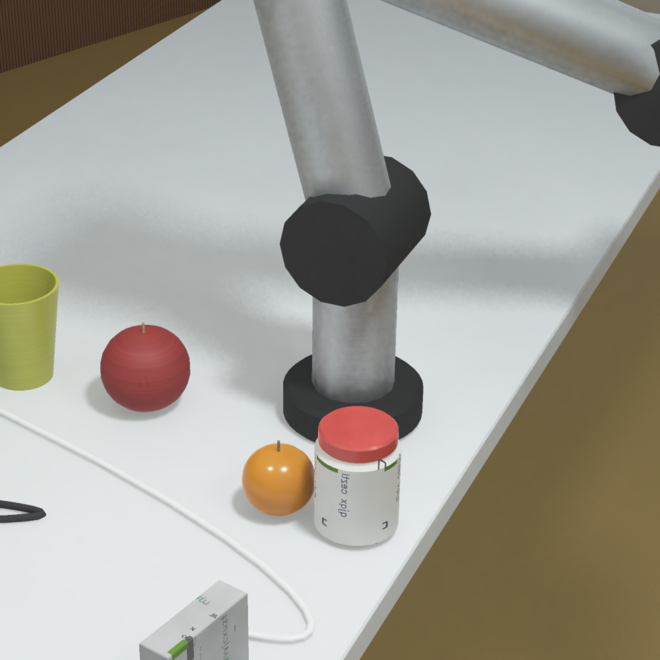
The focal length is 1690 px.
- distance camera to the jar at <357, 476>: 1.4 m
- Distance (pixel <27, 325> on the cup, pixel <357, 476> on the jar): 0.4 m
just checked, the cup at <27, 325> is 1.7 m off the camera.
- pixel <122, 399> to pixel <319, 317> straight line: 0.2 m
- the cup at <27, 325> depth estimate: 1.7 m
